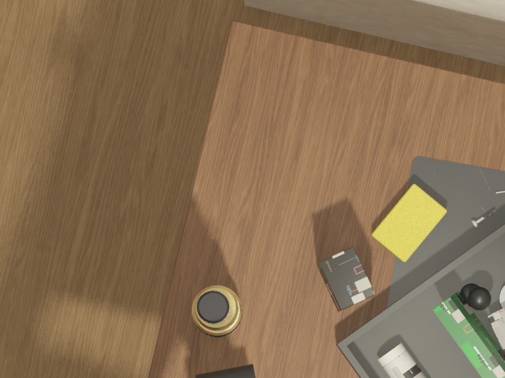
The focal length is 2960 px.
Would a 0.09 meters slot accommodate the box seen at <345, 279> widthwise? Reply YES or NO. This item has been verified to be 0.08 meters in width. YES
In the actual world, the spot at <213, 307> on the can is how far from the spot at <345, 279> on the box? 0.32 meters
